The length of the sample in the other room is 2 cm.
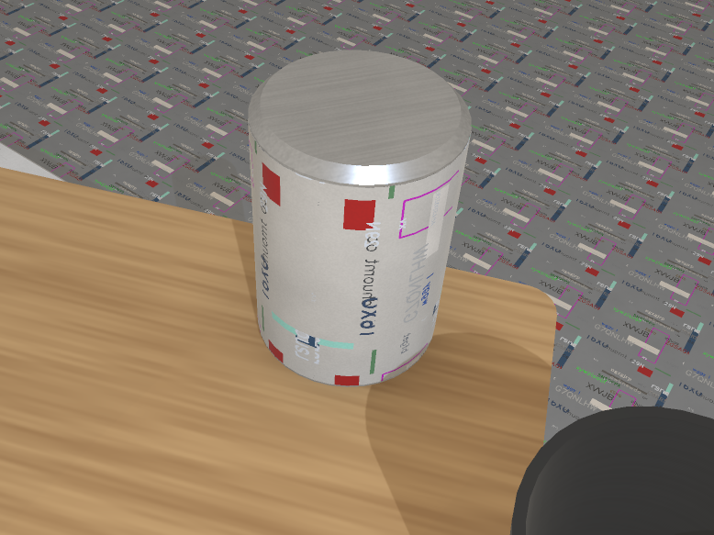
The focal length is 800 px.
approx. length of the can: 13 cm
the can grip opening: 7 cm
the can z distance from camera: 25 cm
